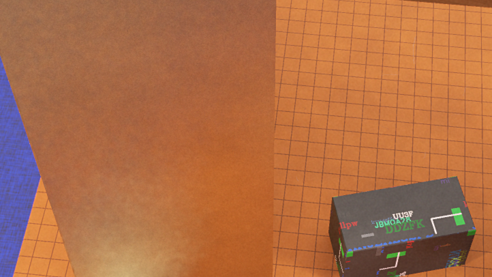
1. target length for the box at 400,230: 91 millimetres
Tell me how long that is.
About 144 millimetres
